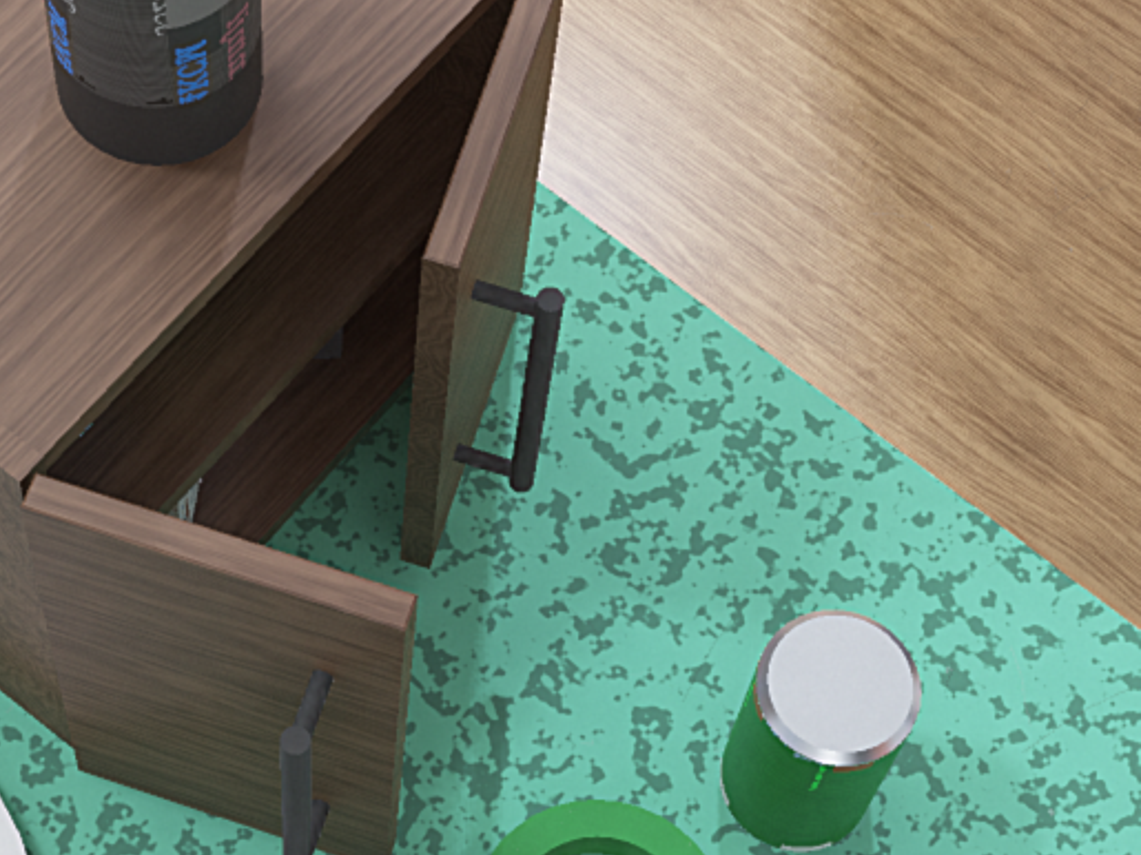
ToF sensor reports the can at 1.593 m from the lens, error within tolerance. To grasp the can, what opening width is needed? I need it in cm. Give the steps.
Depth ~ 159.3 cm, as given
Edge pixels: (748, 696), (889, 766)
Apparent size = sqrt((889 - 748)**2 + (766 - 696)**2) = 157 px
Focal length ~ 2930 px
Real size = depth * apparent size / focal length = 159.3 * 157 / 2930 = 8.5 cm
